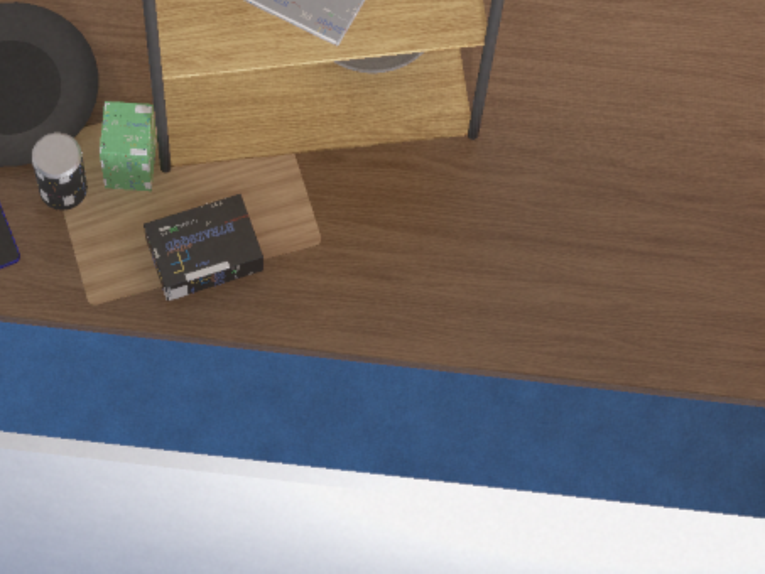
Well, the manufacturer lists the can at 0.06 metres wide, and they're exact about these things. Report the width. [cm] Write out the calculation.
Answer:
True size = 6.0 cm (given)
No estimate is needed, so the answer is 6.0 cm.
